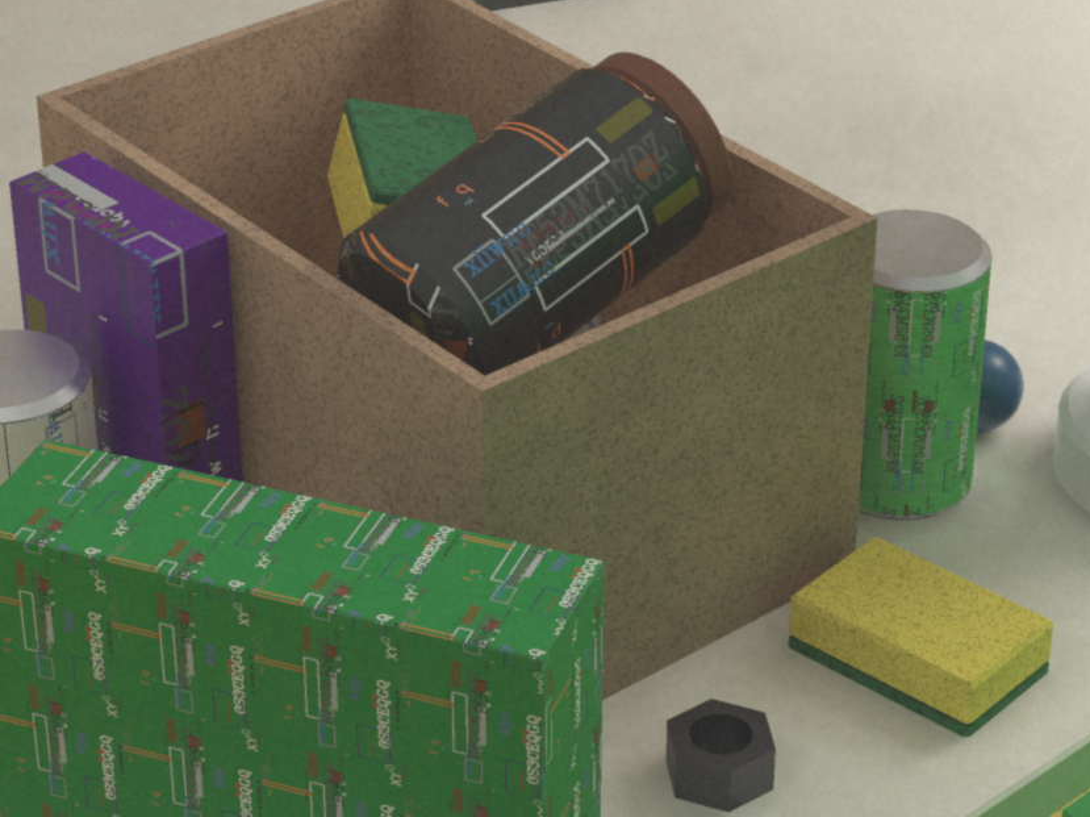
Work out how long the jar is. 14.8 centimeters.
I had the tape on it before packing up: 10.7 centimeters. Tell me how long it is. 10.7 centimeters end to end.
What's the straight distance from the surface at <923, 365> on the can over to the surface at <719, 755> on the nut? I get 15.4 centimeters.
